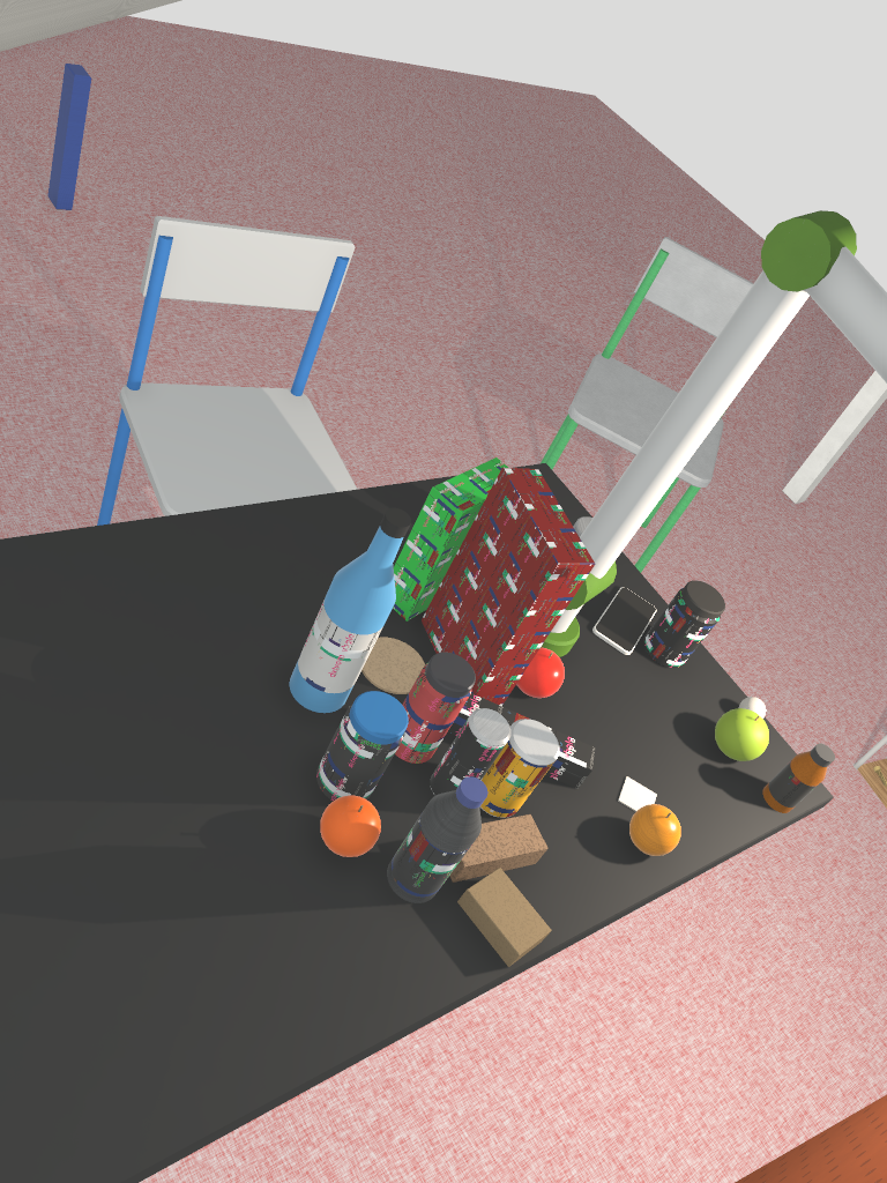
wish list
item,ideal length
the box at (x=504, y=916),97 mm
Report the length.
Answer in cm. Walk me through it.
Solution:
Distance from the camera ≈ 116.4 cm
Edge pixels: (478, 883), (530, 949)
Apparent size = √((530 - 478)² + (949 - 883)²) = 84 px
Focal length ≈ 1050 px
Actual size = distance from the camera × apparent size / focal length = 116.4 × 84 / 1050 = 9.3 cm
